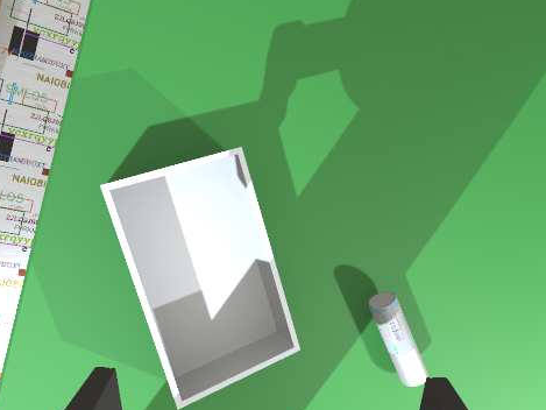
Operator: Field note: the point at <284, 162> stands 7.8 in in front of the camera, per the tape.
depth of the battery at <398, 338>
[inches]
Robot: 8.2 in
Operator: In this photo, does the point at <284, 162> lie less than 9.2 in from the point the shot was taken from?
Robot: yes
